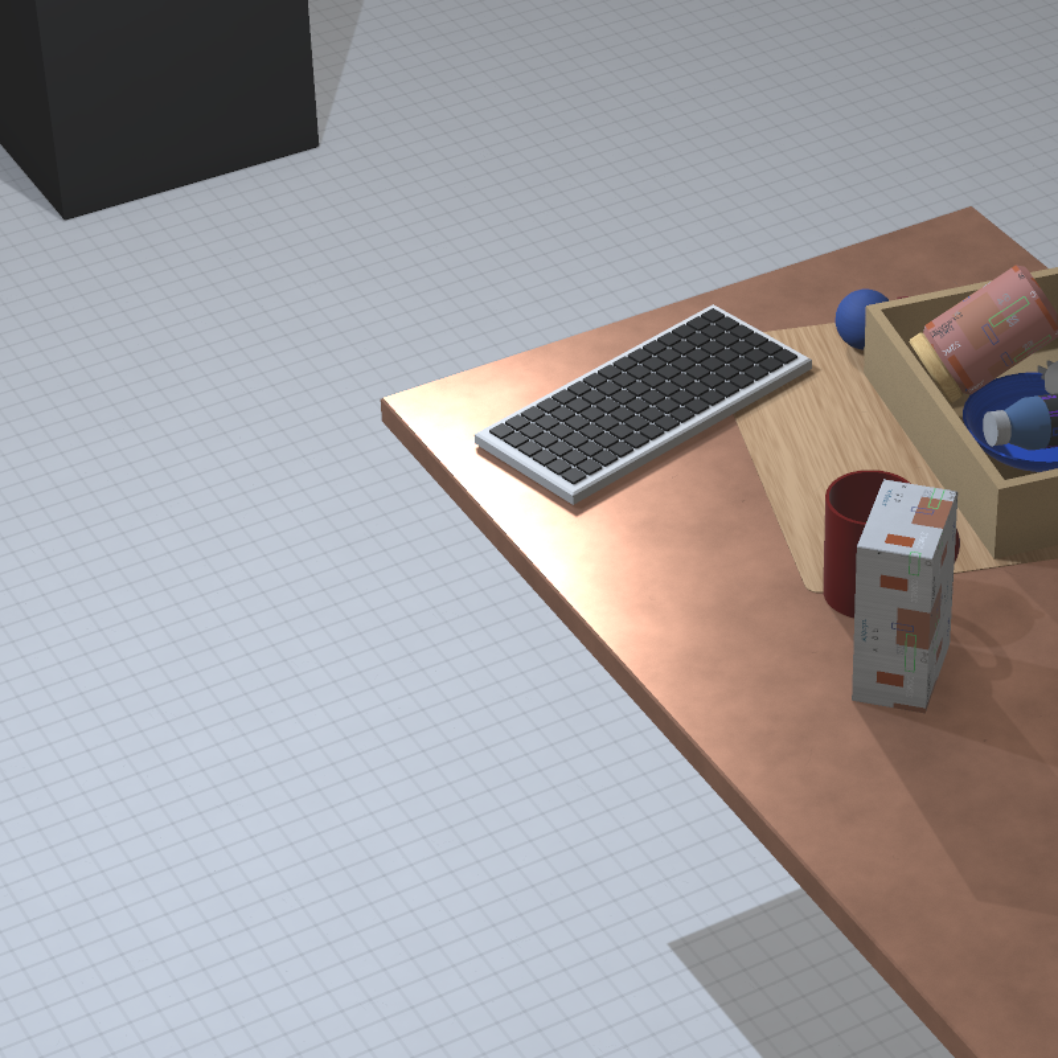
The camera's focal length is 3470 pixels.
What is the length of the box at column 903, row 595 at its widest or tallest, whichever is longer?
0.18 m
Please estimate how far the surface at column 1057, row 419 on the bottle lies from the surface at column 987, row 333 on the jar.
0.11 m
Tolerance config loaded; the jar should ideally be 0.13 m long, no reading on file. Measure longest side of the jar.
0.12 m
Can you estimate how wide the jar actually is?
0.07 m
